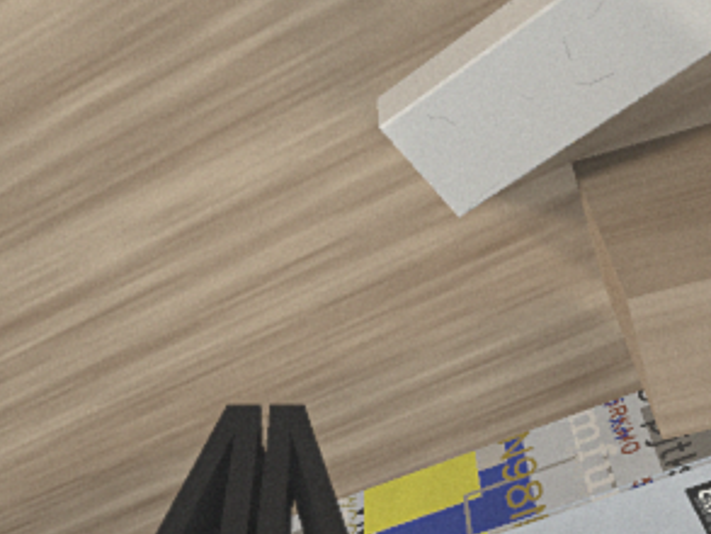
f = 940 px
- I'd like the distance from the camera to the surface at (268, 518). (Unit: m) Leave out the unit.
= 0.104
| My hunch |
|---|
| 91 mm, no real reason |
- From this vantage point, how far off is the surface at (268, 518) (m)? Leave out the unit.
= 0.104
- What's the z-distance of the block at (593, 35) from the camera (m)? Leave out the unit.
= 0.182
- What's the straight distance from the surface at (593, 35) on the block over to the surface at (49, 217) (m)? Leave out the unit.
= 0.133
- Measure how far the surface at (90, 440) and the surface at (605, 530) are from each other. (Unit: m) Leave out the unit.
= 0.14
